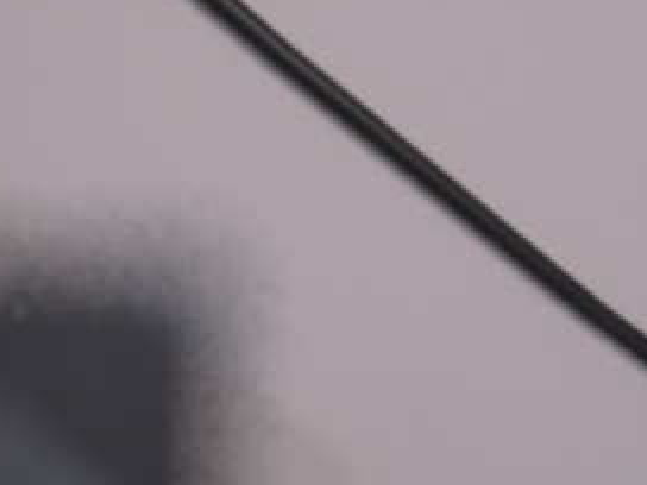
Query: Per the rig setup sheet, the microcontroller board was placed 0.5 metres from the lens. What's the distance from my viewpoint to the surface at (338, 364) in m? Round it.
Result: 0.1 metres
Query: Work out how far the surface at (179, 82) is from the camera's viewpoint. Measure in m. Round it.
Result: 0.1 metres
